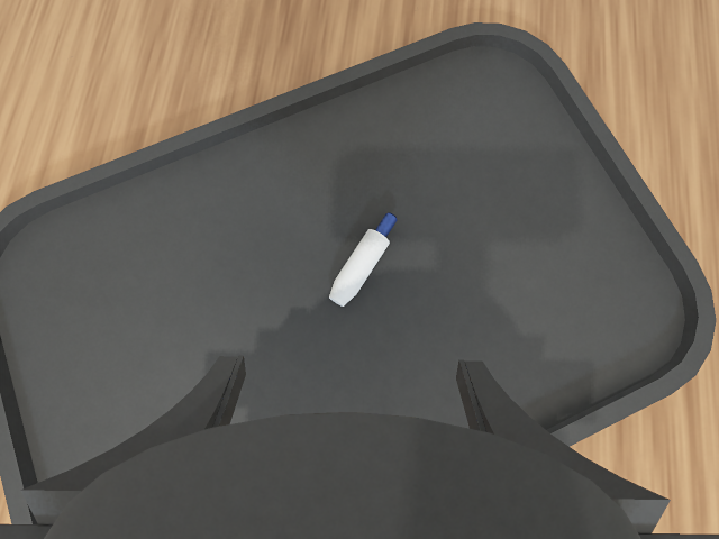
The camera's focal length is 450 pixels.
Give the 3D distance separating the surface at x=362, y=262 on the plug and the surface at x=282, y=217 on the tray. 43 mm
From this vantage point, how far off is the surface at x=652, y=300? 185 mm
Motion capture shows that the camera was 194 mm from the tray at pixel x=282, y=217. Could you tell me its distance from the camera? 194 mm
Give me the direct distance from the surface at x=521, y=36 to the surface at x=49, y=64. 225 mm
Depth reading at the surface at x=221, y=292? 186 mm
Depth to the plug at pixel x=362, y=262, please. 178 mm
